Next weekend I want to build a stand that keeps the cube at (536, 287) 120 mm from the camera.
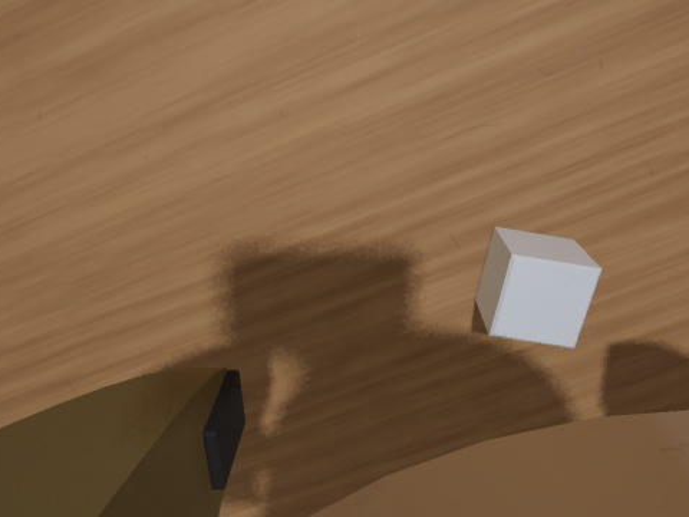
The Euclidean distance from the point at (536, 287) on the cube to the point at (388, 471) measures 87 mm.
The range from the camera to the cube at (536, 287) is 133 mm.
